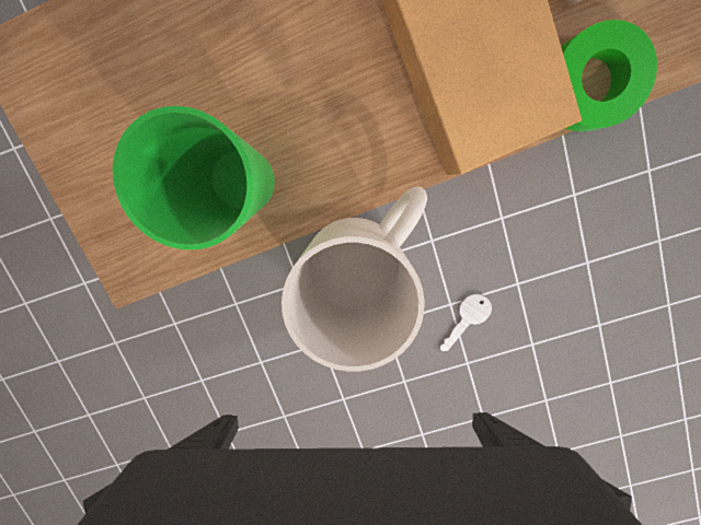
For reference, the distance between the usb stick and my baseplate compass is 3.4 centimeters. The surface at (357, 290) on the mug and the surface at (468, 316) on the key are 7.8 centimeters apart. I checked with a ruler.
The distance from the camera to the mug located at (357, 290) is 23.9 centimeters.
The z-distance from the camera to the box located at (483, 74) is 18.1 centimeters.
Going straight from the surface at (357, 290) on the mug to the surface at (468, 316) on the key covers 7.8 centimeters.
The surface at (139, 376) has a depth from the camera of 26 centimeters.
